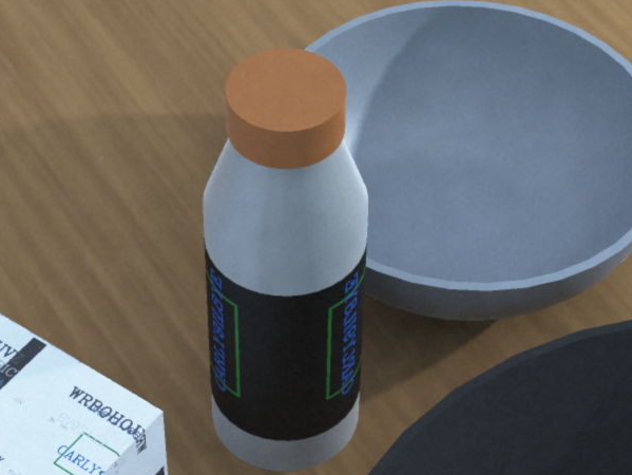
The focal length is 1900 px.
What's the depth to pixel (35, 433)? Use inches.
It's roughly 18.4in from the lens.
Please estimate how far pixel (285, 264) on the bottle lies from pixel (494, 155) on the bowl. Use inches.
roughly 6.6in
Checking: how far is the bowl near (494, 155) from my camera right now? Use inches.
The bowl near (494, 155) sits about 24.9in away.
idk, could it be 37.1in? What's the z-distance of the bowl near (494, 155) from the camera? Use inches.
That's 24.9in.
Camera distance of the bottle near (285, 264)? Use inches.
Maybe 19in.
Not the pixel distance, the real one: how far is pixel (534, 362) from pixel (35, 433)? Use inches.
About 5.6in, straight-line.
